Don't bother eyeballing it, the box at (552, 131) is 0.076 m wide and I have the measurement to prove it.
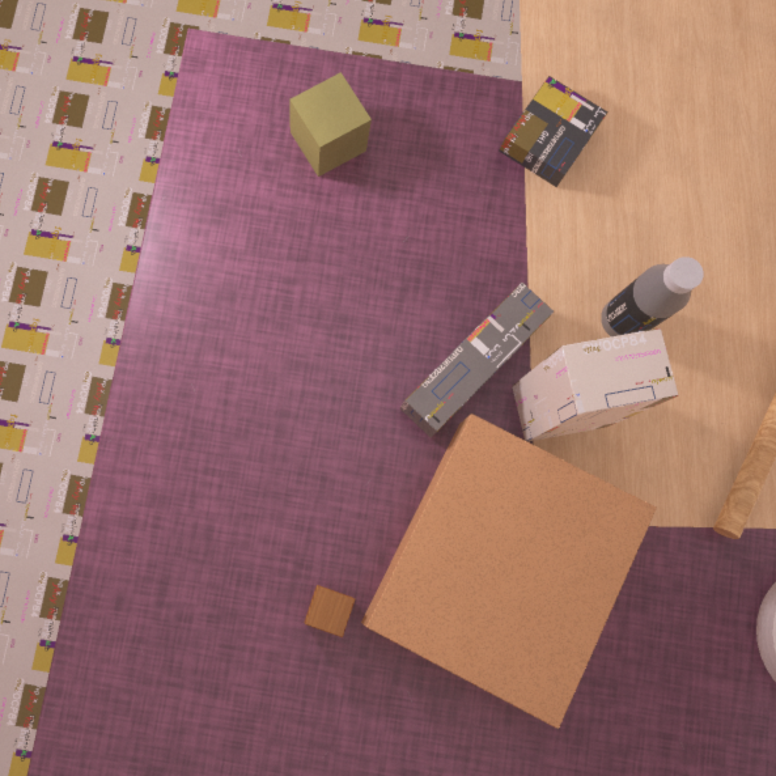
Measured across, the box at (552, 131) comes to 0.076 m.
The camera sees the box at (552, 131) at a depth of 0.861 m.
